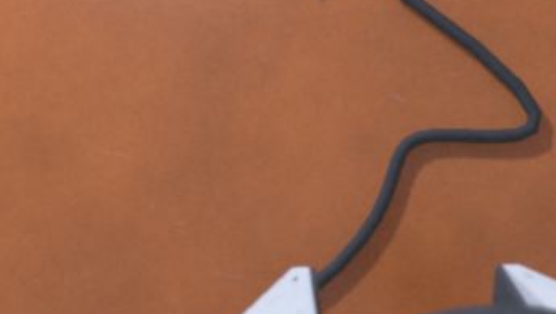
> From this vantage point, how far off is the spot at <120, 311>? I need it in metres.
Roughly 0.28 m.
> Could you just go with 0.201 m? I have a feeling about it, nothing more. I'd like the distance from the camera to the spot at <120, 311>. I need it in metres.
Roughly 0.28 m.
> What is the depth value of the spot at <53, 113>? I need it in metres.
Roughly 0.298 m.
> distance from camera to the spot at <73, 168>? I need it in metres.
Roughly 0.293 m.
